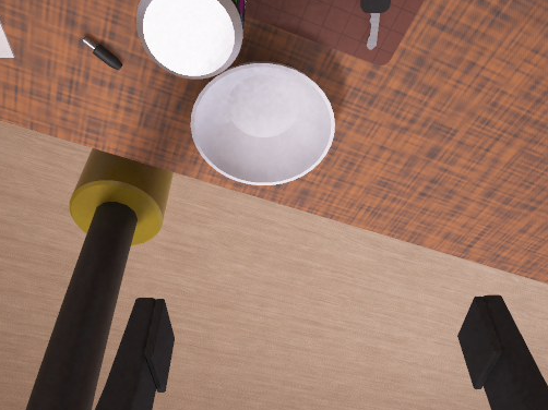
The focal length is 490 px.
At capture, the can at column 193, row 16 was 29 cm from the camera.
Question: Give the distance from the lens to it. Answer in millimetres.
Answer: 290 mm

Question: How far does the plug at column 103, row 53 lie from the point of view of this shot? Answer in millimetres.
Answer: 463 mm

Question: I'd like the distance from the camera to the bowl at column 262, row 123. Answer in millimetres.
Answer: 521 mm

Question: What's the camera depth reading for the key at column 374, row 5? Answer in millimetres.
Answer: 440 mm

